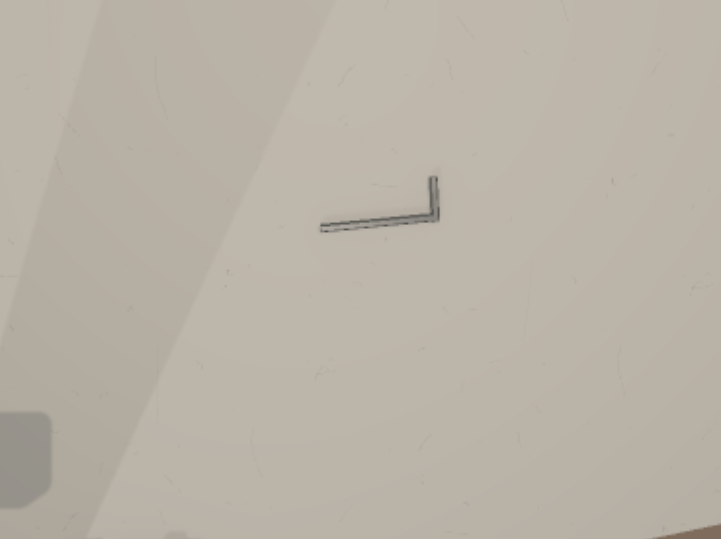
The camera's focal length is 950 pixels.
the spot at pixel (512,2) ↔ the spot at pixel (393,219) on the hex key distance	3.9 inches
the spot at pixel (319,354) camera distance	16.5 inches
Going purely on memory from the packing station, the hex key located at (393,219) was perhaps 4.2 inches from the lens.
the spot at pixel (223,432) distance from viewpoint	16.6 inches
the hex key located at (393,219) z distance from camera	15.9 inches
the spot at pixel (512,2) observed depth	15.4 inches
